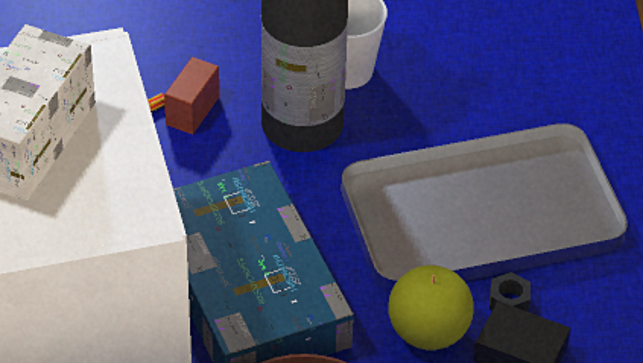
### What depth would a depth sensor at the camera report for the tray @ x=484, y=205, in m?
2.22 meters.

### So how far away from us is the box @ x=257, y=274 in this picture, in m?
2.09 meters.

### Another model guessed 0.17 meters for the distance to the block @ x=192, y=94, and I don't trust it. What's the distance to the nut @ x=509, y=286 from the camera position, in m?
2.14 meters.

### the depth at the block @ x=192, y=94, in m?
2.26 meters.

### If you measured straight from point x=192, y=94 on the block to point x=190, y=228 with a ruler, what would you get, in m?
0.19 meters.

